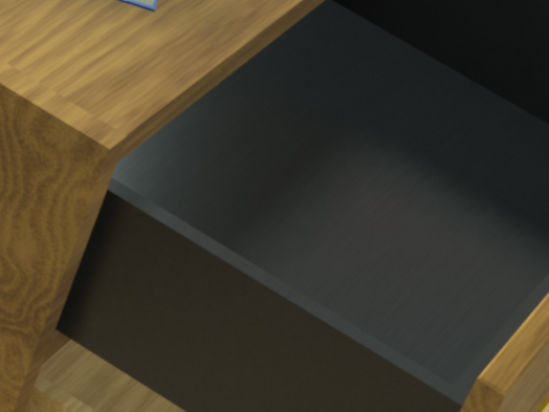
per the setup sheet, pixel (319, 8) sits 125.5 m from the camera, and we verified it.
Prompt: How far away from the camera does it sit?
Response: About 125.5 cm, going by the photo. Is 125.5 m a typo?

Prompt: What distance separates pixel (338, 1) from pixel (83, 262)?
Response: about 33.7 cm

